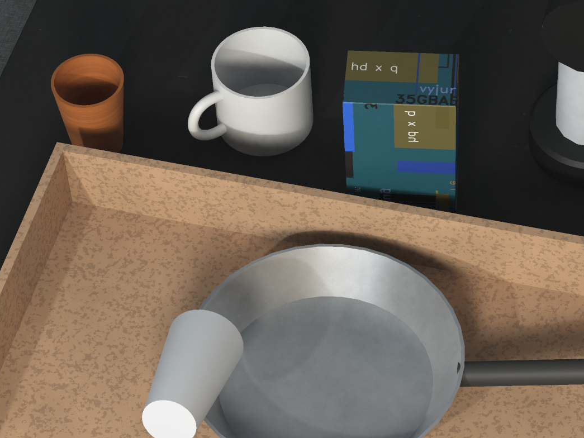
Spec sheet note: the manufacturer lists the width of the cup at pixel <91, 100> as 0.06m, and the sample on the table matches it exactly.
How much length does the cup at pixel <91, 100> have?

0.08m

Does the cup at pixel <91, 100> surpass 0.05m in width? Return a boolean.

true

